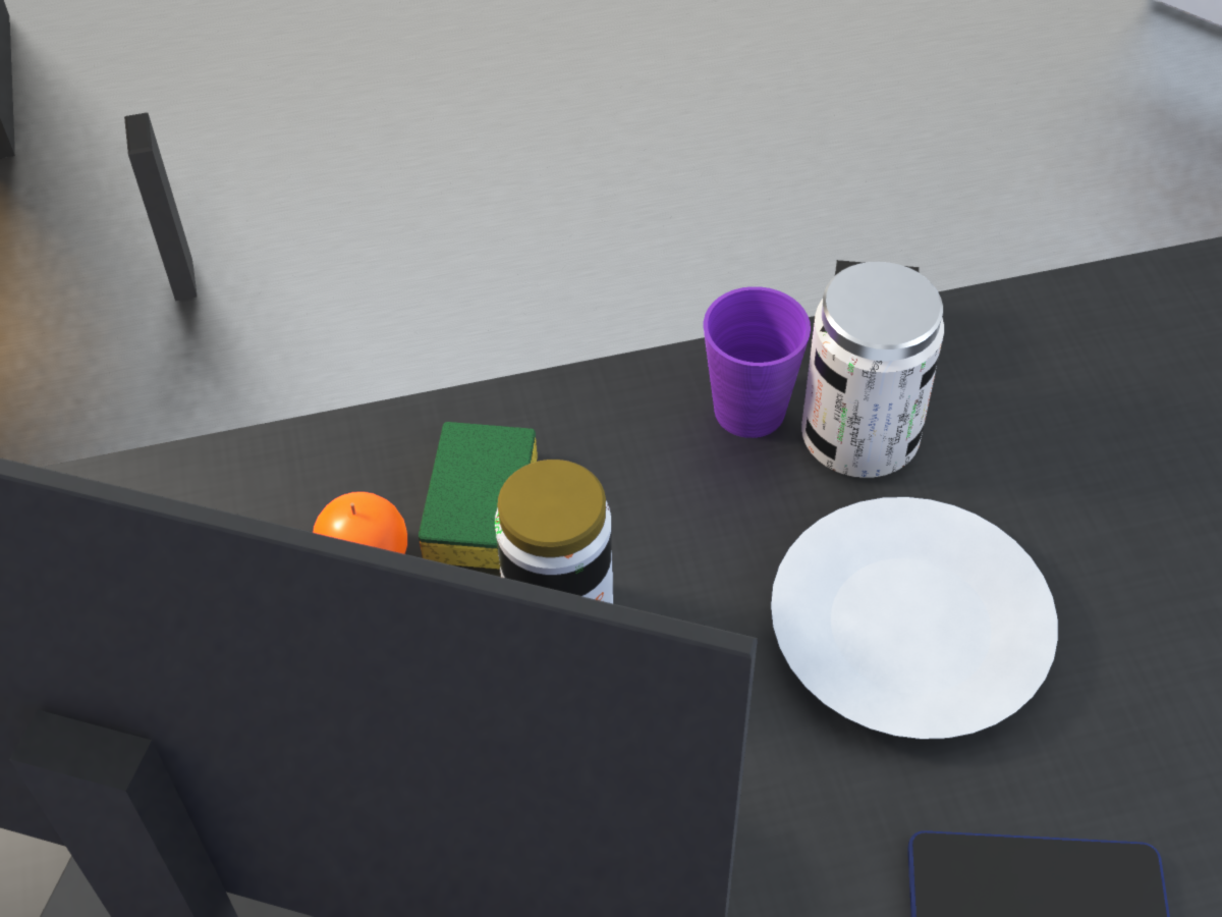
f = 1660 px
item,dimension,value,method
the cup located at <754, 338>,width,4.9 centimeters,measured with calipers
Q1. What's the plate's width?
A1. 13.5 centimeters.

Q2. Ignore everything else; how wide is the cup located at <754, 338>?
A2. 4.9 centimeters.

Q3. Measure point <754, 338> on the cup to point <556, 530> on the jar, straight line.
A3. 20.5 centimeters.

